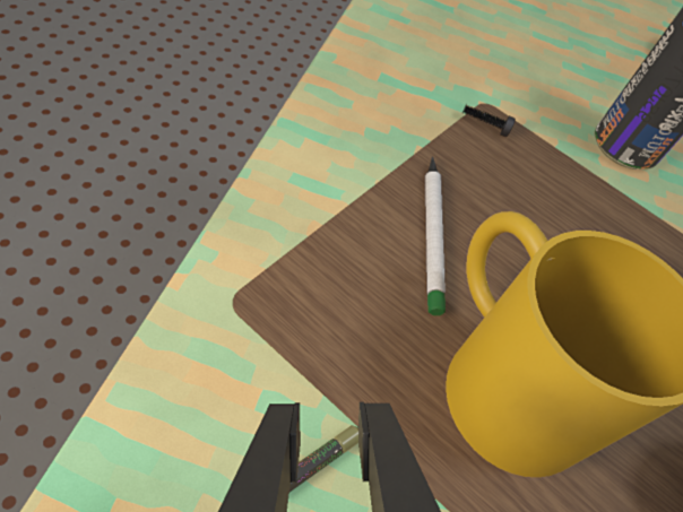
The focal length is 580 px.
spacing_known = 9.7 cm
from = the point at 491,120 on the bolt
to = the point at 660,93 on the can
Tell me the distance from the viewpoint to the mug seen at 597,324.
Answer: 25.2 cm
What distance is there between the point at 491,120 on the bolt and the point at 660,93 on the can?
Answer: 9.7 cm
